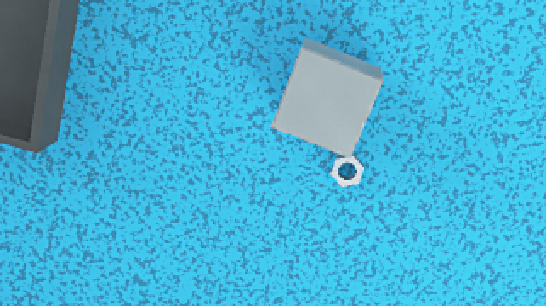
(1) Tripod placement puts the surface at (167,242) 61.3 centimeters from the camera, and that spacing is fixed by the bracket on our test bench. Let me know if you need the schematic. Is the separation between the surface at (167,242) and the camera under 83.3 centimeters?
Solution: yes
